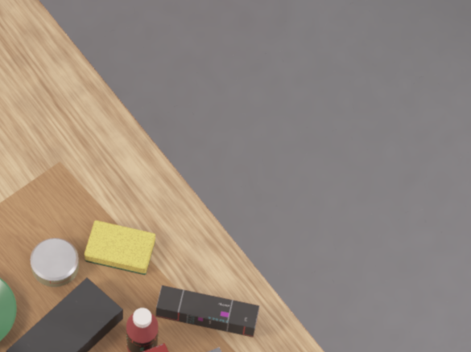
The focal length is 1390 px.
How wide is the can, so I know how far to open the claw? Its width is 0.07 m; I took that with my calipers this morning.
0.07 m
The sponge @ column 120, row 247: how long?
0.1 m
